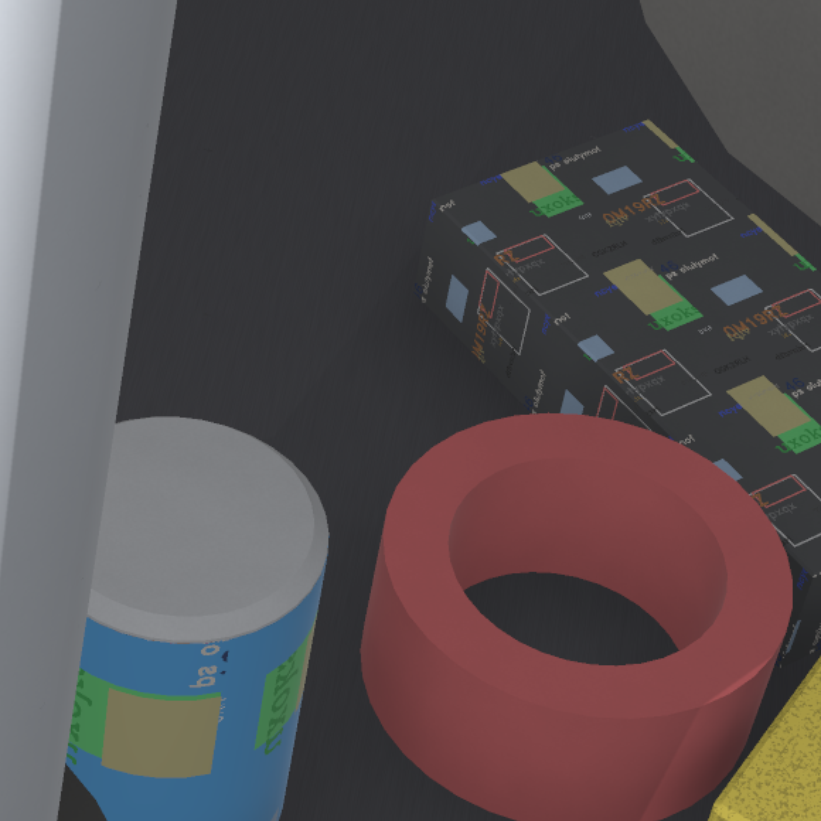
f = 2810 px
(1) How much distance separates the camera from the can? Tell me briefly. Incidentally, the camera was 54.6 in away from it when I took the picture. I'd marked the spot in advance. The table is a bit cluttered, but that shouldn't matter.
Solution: The distance from the camera to the can is 54.6 in.
